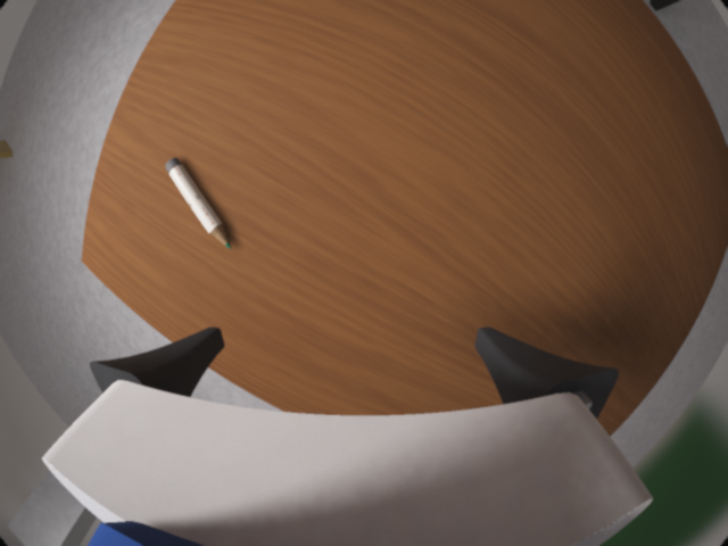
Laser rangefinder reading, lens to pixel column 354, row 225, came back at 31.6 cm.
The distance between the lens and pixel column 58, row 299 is 160.8 cm.
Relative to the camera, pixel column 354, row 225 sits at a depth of 31.6 cm.
